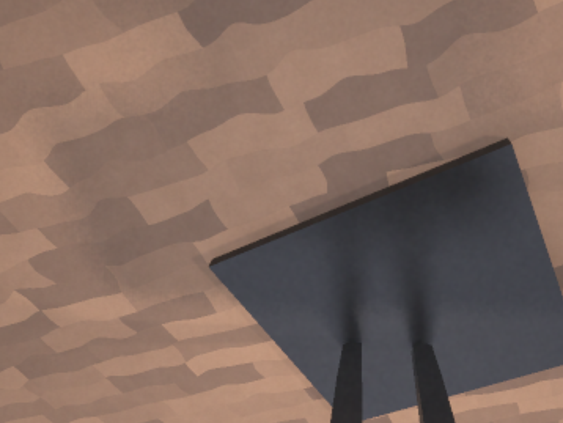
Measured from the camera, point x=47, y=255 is 145 millimeters away.
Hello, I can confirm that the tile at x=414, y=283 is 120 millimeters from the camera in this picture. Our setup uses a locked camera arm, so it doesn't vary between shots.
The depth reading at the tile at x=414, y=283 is 120 millimeters.
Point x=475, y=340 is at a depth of 130 millimeters.
